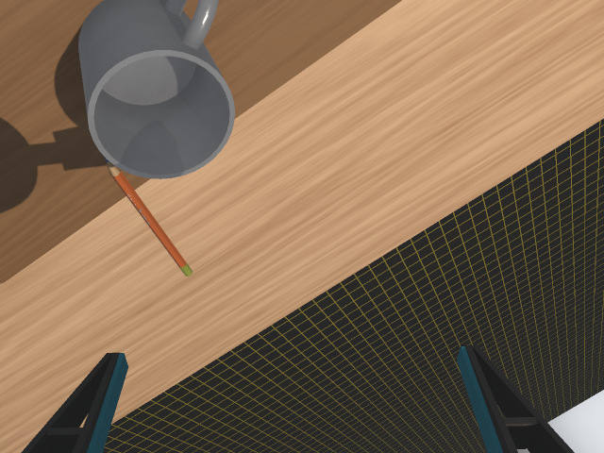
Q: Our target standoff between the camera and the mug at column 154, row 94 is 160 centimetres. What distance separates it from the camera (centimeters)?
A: 35.3 centimetres
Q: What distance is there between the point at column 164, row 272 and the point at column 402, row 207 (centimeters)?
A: 25 centimetres
